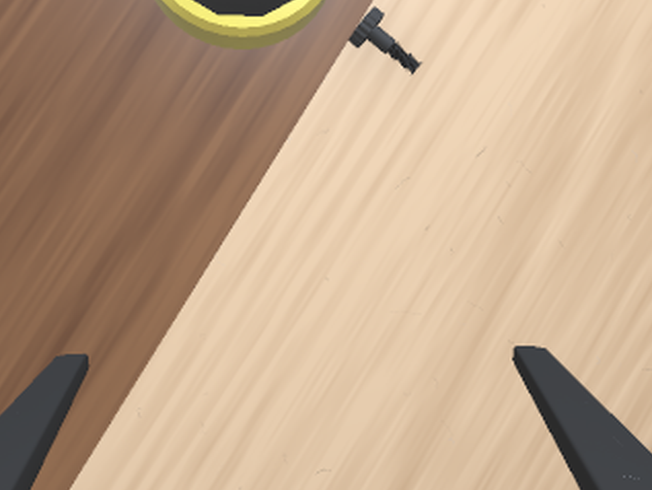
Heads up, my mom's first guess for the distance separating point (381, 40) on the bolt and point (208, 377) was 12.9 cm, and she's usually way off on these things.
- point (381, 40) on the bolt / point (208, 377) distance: 16.9 cm
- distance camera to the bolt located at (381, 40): 31.9 cm
